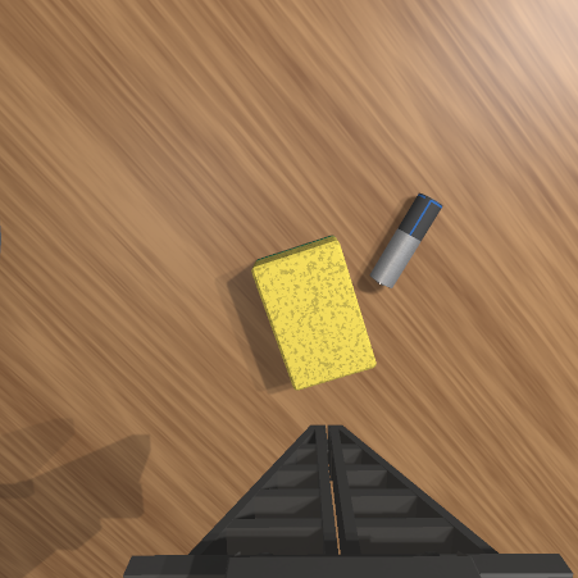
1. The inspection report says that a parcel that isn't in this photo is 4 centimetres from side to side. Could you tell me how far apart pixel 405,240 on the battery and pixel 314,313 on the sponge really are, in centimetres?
7.8
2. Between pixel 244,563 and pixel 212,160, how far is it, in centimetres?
25.9
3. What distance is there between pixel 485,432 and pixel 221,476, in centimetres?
21.5
